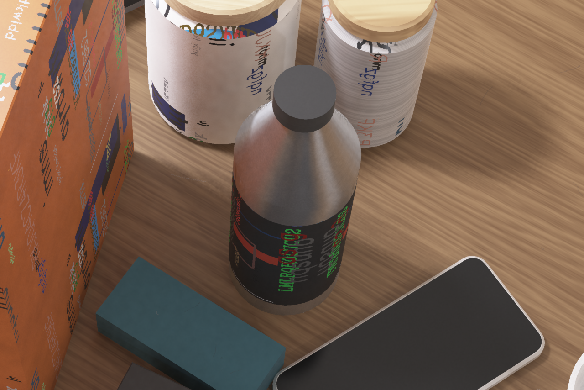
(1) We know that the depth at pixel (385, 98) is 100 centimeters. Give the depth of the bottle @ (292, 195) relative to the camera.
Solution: 86.8 centimeters
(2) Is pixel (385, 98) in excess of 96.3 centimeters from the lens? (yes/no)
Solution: yes
